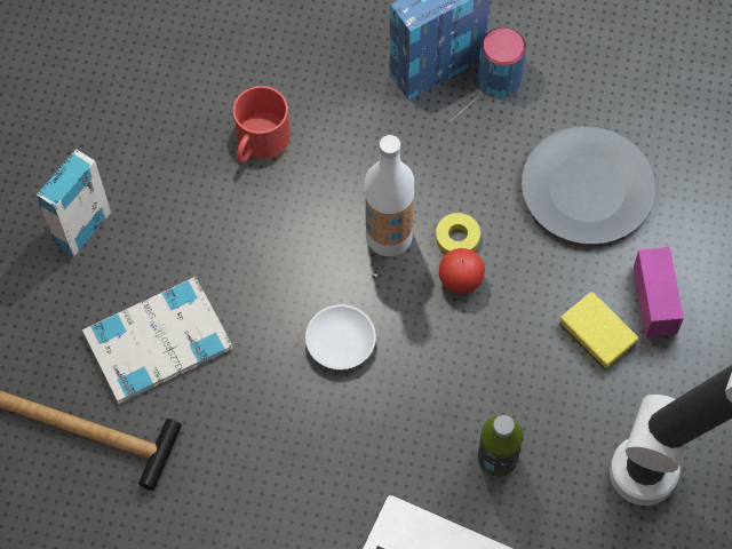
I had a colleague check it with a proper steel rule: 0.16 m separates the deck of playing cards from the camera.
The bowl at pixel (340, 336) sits 2.72 m from the camera.
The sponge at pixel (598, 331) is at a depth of 2.7 m.
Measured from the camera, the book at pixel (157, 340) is 2.71 m away.
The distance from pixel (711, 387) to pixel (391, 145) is 0.61 m.
